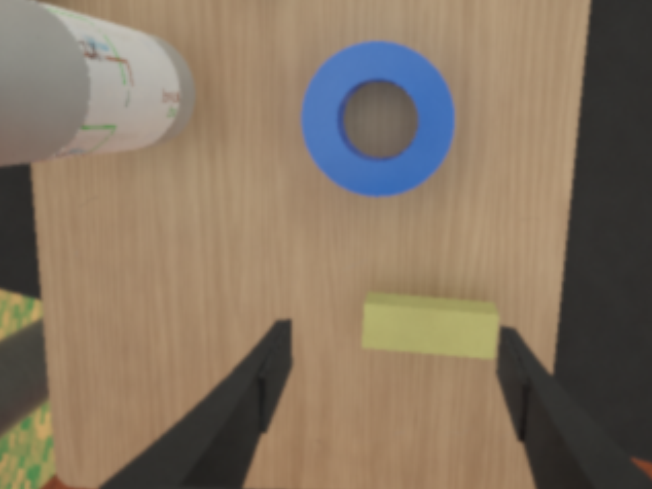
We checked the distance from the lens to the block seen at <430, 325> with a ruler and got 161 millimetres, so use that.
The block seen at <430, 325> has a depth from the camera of 161 millimetres.
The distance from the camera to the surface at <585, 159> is 151 millimetres.
